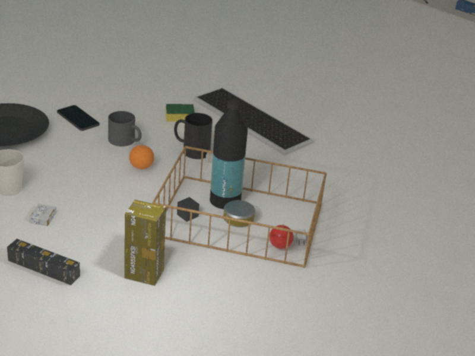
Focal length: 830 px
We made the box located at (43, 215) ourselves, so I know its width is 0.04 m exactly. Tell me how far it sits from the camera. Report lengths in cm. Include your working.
Real span ≈ 4.0 cm (as stated)
Edge pixels: (32, 213), (53, 216)
Apparent span = √((53 - 32)² + (216 - 213)²) = 21 px
Distance from the camera = focal length · real span / apparent span = 830 · 4.0 / 21 = 158.1 cm
